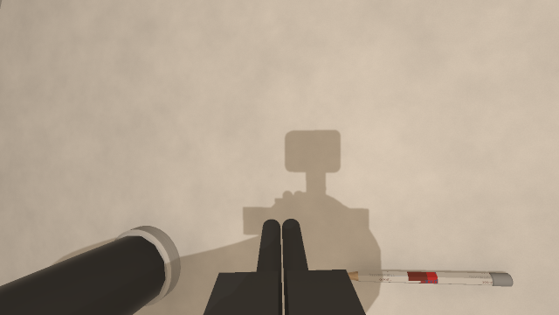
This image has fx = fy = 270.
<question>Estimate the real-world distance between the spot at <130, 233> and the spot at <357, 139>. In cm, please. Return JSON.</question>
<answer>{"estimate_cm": 27}</answer>
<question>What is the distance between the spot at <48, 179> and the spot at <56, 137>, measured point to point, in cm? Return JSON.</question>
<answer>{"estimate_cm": 6}</answer>
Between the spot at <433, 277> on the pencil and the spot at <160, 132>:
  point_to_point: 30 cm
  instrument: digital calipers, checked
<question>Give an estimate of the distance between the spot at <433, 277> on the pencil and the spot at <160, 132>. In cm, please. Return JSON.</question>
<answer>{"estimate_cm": 30}</answer>
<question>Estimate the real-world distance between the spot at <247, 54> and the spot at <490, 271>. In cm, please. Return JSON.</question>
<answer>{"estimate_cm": 29}</answer>
